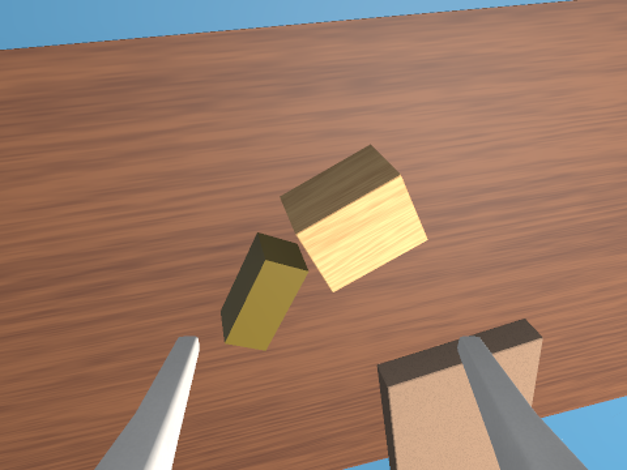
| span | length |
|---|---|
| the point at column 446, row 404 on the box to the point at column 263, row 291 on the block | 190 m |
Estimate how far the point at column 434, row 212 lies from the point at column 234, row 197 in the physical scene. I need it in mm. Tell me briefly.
Around 121 millimetres, point to point.

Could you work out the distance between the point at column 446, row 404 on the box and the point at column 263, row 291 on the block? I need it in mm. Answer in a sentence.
Roughly 190 millimetres. The 190 m figure must have the wrong number or unit.

